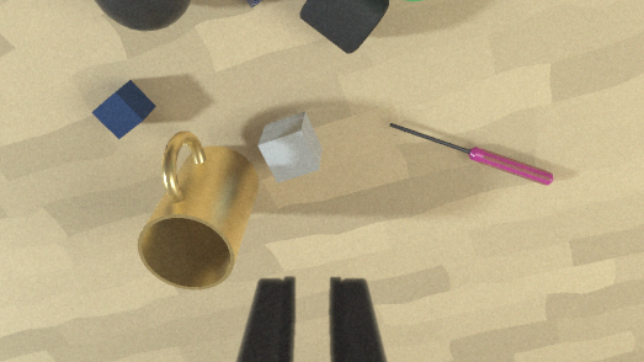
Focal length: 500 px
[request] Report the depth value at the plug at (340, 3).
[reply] 32 cm
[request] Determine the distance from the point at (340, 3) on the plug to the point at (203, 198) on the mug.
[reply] 17 cm
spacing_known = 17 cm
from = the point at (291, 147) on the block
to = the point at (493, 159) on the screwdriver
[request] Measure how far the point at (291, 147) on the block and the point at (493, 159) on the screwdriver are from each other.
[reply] 17 cm
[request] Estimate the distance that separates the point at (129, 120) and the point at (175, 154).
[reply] 7 cm
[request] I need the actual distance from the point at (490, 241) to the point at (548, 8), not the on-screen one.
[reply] 22 cm
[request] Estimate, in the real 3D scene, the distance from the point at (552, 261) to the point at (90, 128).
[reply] 45 cm
